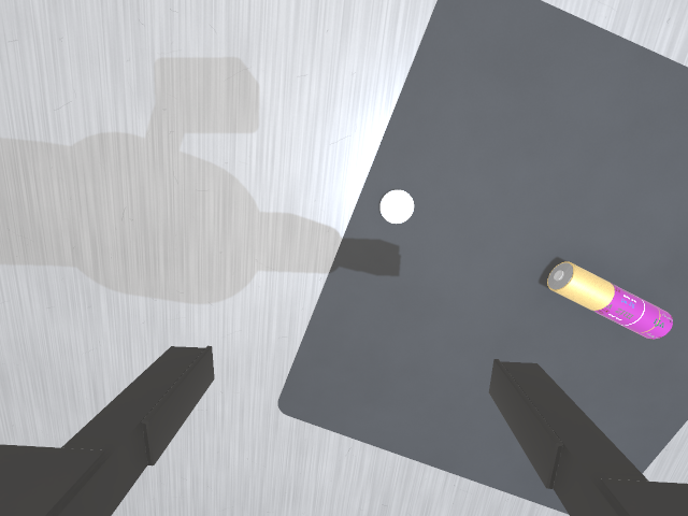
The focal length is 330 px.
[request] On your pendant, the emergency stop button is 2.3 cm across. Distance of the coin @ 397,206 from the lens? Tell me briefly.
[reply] Maybe 18.7 cm.
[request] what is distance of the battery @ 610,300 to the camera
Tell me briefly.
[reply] Roughly 17.9 cm from the viewpoint.
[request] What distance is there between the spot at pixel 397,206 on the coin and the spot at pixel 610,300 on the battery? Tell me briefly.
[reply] Estimated: 12.5 cm.
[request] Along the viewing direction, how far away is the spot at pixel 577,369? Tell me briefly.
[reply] 21.2 cm from the camera.
